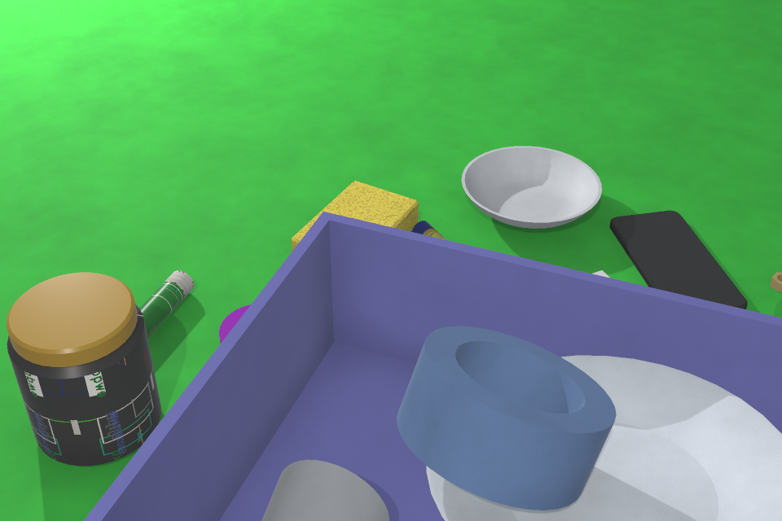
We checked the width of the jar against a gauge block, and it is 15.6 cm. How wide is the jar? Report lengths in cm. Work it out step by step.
Physical span ≈ 15.6 cm, as given
There's nothing to calculate: the width is 15.6 cm.
